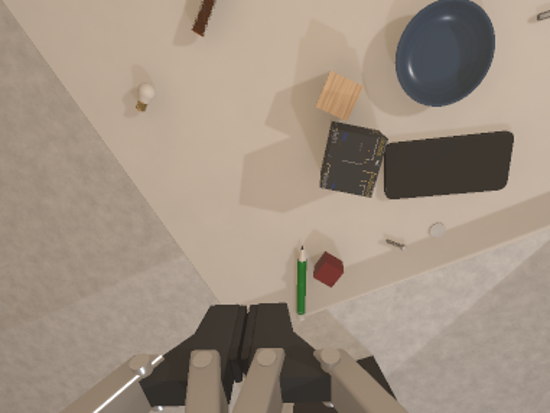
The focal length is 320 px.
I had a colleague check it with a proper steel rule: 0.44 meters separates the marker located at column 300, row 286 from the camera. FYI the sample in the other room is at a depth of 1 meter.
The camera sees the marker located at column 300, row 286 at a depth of 0.44 meters.
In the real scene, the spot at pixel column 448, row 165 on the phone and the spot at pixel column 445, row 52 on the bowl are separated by 0.12 meters, point to point.
